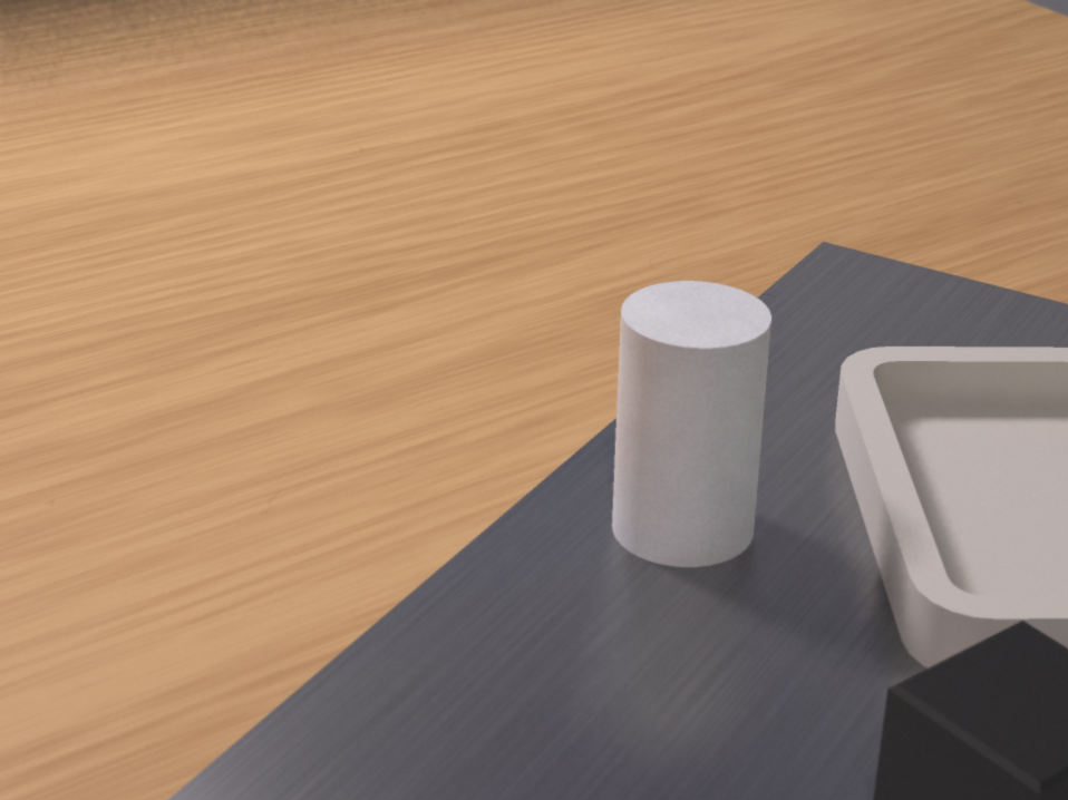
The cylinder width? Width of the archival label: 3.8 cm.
2.9 cm.
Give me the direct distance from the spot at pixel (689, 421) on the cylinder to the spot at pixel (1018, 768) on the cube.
11.2 cm.
